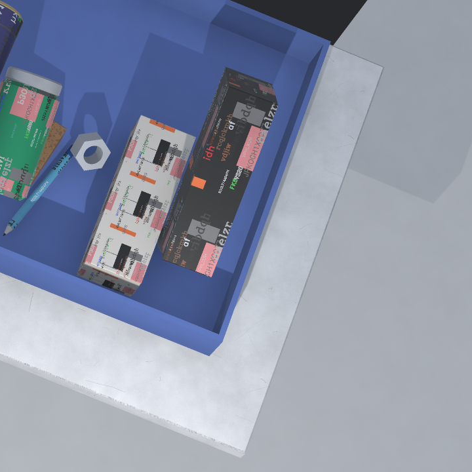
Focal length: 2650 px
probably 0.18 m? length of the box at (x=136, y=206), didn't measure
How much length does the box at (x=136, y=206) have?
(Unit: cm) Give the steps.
Depth ≈ 312.0 cm
Edges: (105, 286), (167, 125)
Span in the image = √((167 - 105)² + (286 - 125)²) = 173 px
Actual span = depth · span in the image / focal length = 312.0 · 173 / 2650 = 20.4 cm
